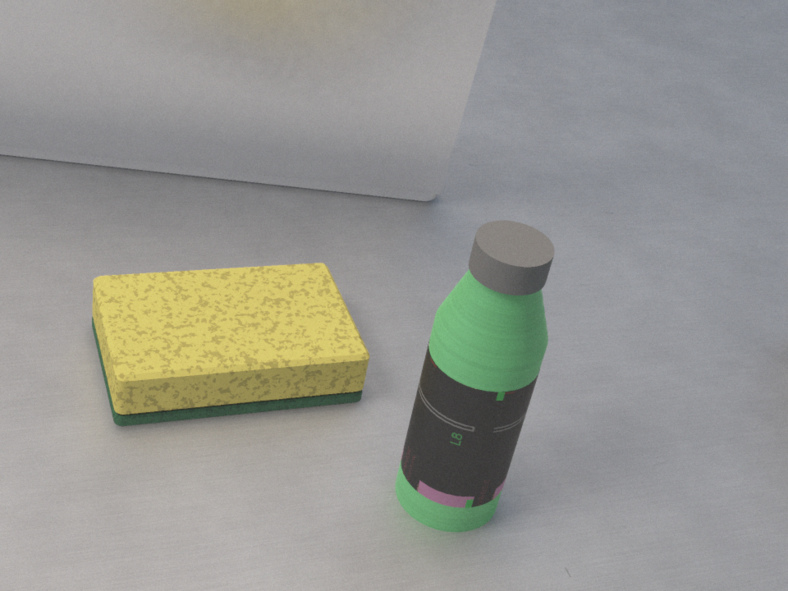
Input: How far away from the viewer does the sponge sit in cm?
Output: 54.5 centimeters
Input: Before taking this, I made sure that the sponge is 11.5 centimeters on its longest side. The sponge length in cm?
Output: 11.5 centimeters
